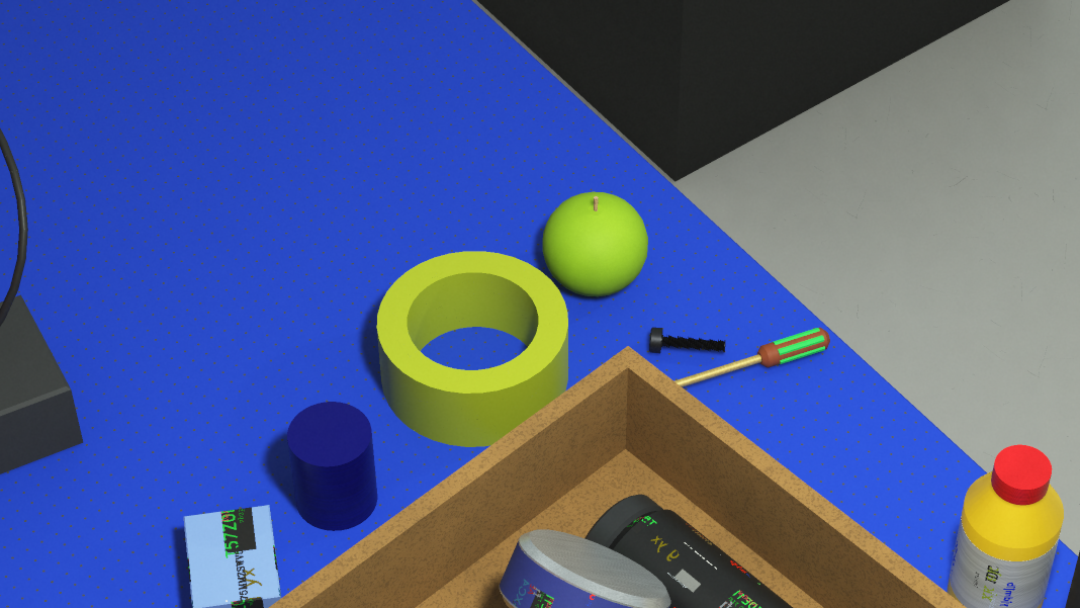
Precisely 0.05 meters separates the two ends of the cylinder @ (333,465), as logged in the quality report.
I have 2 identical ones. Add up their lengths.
0.1 meters
